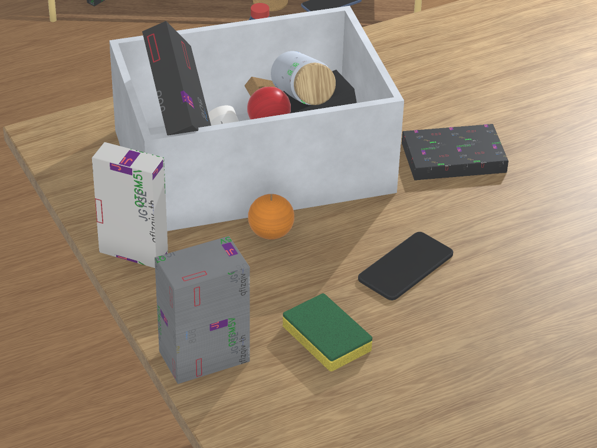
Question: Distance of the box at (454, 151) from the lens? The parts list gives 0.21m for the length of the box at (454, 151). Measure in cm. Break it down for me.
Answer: Real span ≈ 21.0 cm (your figure)
Edge pixels: (405, 155), (502, 147)
Span in the image = √((502 - 405)² + (155 - 147)²) = 97 px
Focal length ≈ 1590 px
Distance = focal length · real span / span in the image = 1590 · 21.0 / 97 = 344.2 cm
